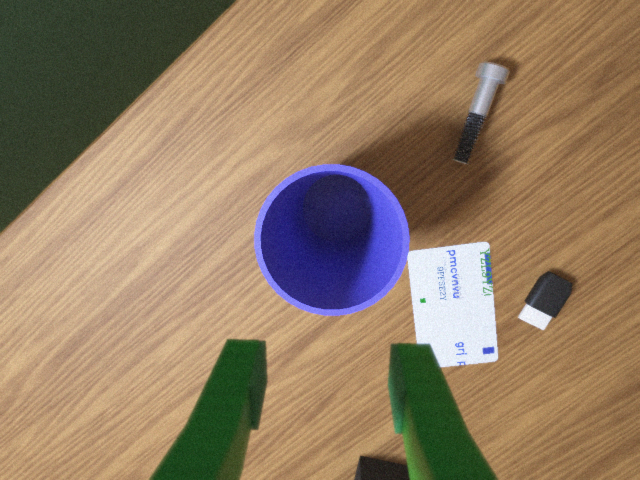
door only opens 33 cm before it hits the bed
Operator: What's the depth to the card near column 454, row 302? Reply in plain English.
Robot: The range from the camera to the card near column 454, row 302 is 34 cm.
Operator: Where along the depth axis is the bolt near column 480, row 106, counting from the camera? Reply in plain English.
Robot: The camera is separated from the bolt near column 480, row 106 by 30 cm.
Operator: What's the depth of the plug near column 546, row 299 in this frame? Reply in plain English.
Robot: The plug near column 546, row 299 sits 33 cm from the camera.
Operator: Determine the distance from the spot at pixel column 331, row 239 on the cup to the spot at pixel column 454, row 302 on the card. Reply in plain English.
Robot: Going straight from the spot at pixel column 331, row 239 on the cup to the spot at pixel column 454, row 302 on the card covers 9 cm.
